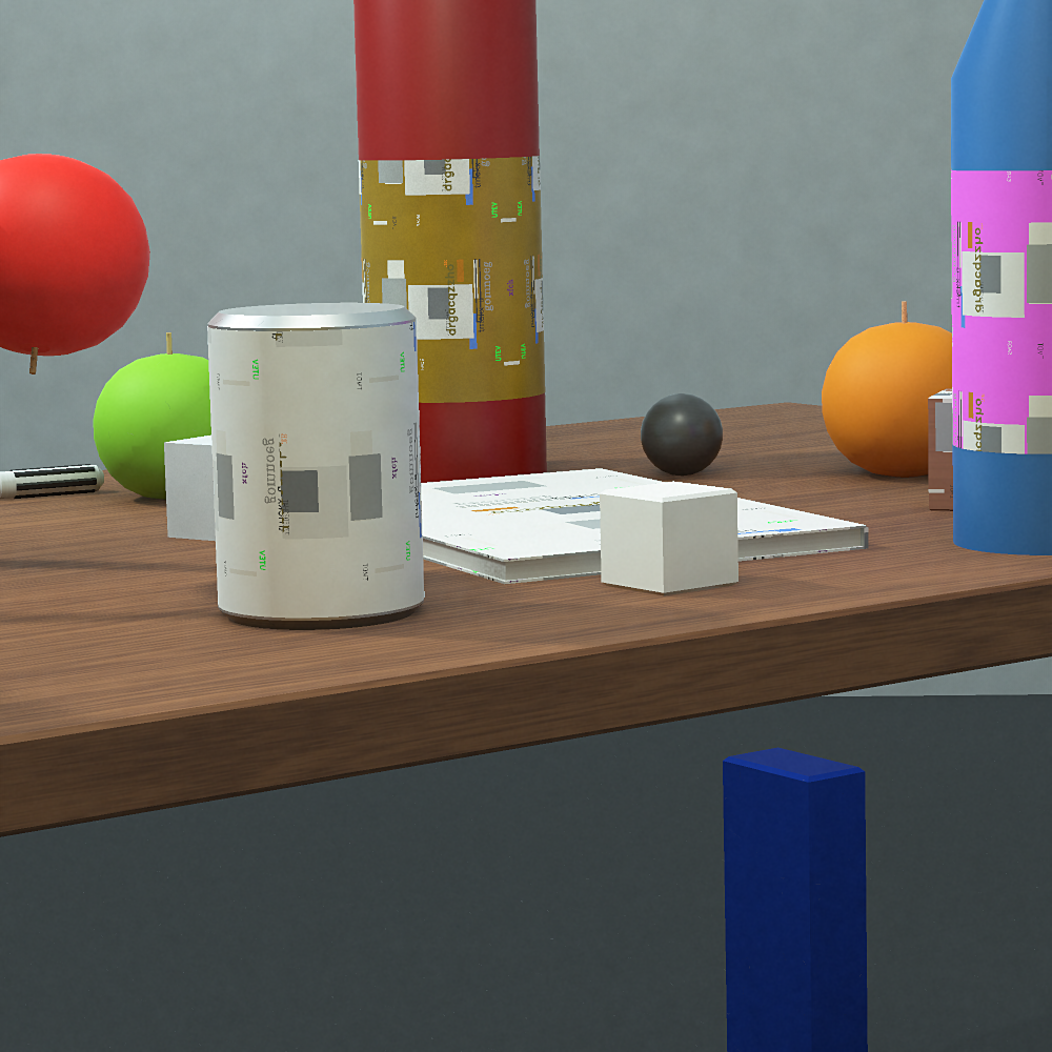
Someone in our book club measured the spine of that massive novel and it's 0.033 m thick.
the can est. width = 0.073 m
